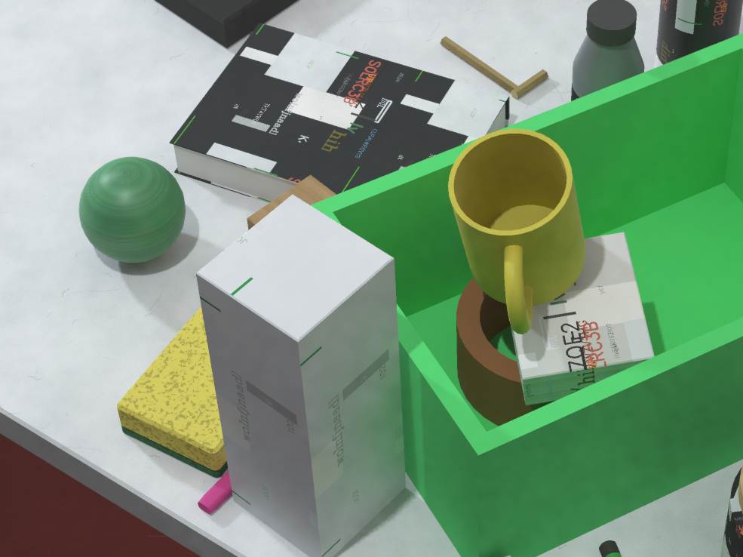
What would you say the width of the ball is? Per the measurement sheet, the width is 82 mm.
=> 82 mm
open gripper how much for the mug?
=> 81 mm
